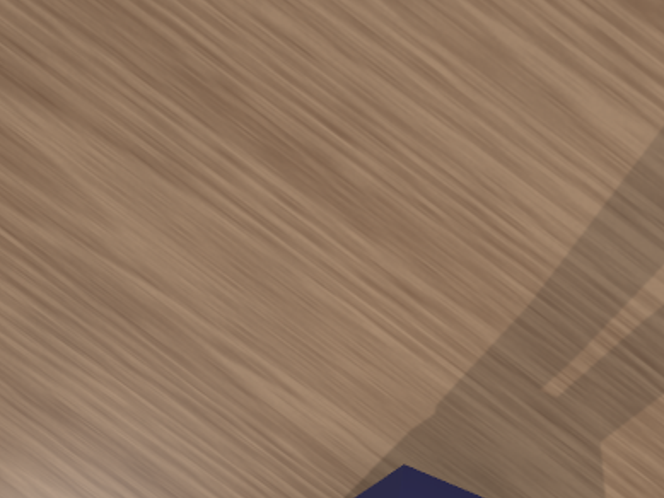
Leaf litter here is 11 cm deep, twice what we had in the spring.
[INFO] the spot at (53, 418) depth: 14 cm
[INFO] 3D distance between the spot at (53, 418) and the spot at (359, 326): 6 cm
